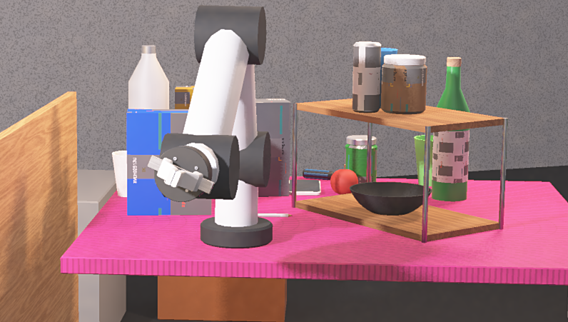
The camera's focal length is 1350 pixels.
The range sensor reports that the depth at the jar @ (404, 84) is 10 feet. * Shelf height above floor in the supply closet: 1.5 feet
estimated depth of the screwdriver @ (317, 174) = 11.9 feet
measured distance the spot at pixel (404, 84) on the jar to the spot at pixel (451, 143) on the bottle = 1.2 feet
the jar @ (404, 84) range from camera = 10 feet
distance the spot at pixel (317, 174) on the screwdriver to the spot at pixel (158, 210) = 2 feet
